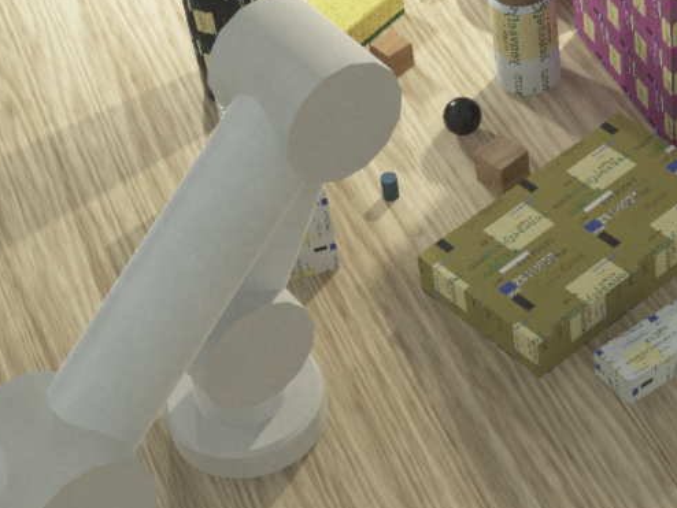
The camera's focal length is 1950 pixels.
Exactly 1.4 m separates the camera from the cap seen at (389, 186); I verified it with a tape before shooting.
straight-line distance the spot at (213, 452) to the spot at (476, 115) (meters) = 0.3
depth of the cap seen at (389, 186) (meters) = 1.4
